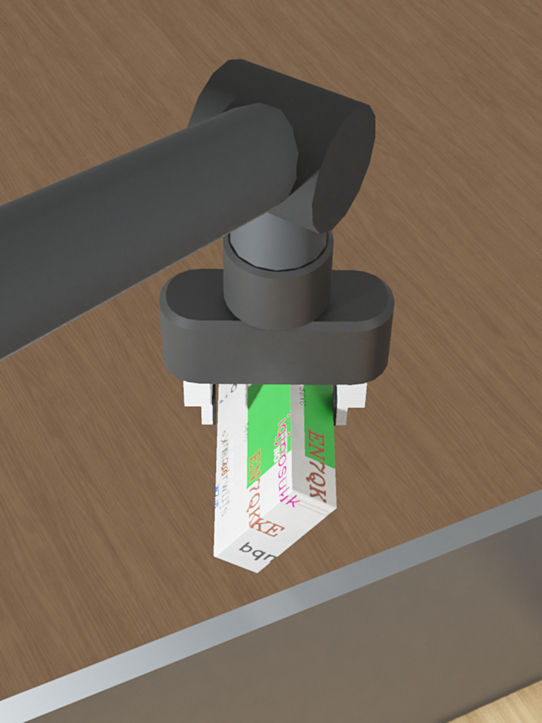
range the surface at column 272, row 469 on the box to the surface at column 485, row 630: 9.9in
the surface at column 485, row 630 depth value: 44in
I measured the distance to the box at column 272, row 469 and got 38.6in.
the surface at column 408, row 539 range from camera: 101.2in
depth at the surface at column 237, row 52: 145.4in
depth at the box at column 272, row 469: 38.6in
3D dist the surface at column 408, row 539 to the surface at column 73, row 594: 22.8in
